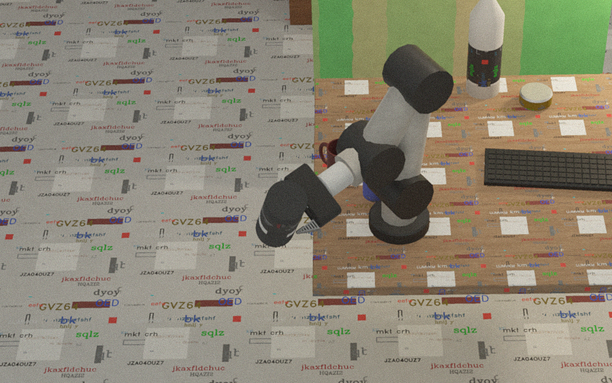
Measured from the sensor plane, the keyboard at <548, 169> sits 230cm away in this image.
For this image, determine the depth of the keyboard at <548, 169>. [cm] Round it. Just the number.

230

